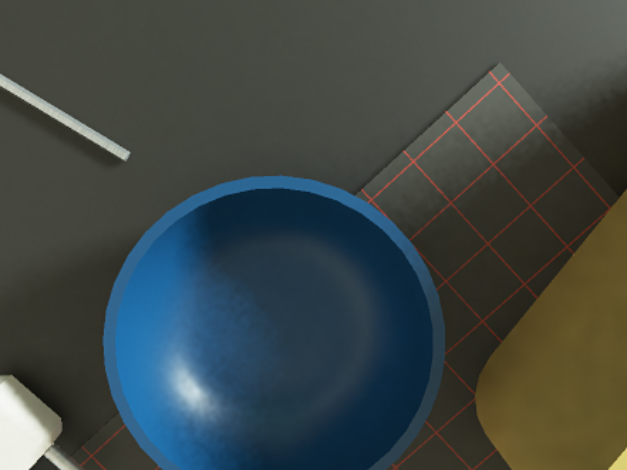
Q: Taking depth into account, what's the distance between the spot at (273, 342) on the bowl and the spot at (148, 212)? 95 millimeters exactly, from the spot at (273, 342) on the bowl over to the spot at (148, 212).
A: The answer is 95 millimeters.
